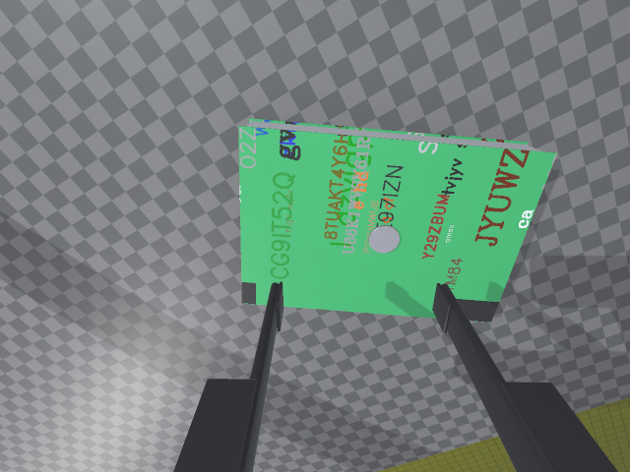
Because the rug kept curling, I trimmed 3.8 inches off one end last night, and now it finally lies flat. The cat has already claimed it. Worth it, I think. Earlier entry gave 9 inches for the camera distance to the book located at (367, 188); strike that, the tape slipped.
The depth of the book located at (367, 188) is 8.1 inches.
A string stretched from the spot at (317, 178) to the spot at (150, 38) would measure 5 inches.
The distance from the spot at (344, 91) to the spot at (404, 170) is 2.4 inches.
